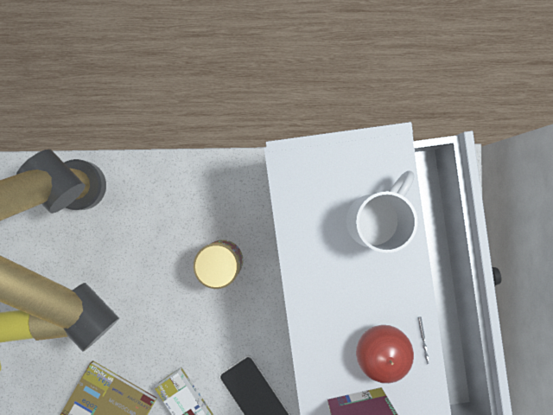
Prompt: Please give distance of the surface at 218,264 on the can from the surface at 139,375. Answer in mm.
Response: Approx. 285 millimeters.

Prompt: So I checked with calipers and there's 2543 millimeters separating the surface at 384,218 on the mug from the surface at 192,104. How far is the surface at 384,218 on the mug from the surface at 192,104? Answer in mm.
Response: 2543 millimeters.

